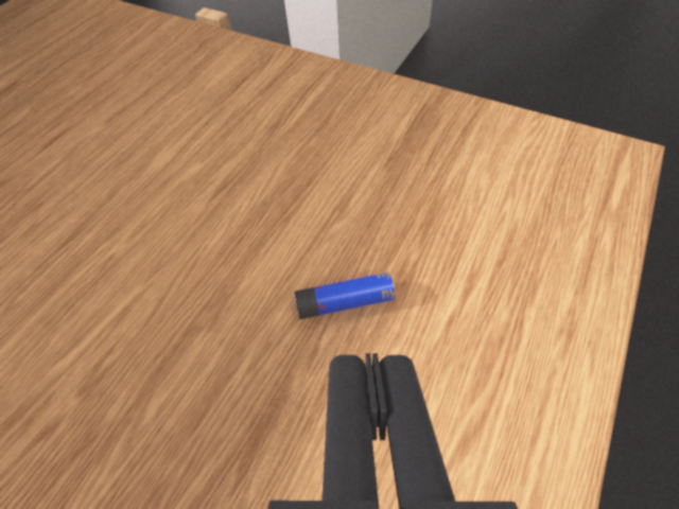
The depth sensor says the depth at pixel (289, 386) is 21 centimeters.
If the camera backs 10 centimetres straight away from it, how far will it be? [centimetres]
31
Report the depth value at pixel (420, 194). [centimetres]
27.4
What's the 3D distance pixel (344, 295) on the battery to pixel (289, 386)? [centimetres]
5.2
